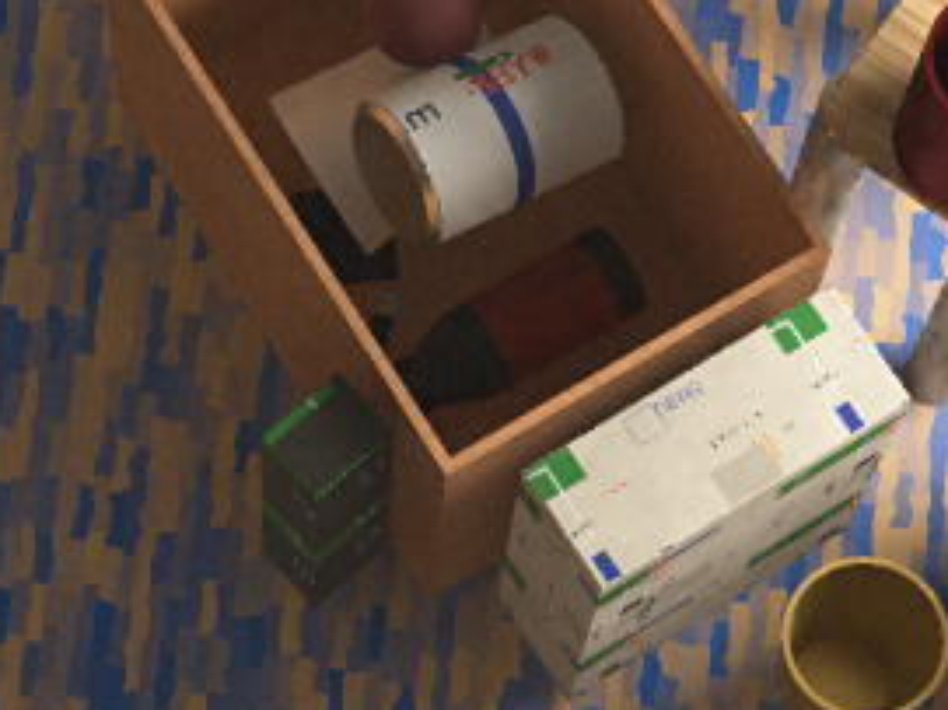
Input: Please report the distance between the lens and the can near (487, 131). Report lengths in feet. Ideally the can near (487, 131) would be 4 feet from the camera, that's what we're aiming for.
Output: 6 feet
